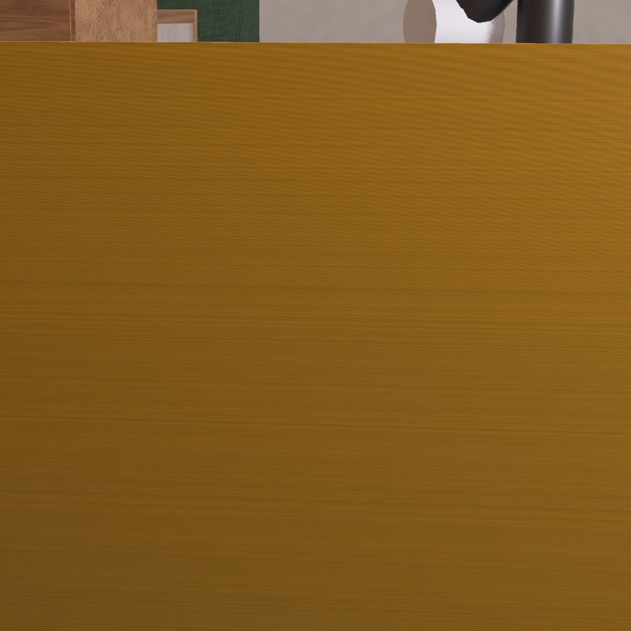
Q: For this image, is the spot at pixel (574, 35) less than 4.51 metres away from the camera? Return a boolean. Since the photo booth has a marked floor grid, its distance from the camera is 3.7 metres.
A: true
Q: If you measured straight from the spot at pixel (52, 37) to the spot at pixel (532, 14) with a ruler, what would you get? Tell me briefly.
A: Going straight from the spot at pixel (52, 37) to the spot at pixel (532, 14) covers 0.48 metres.
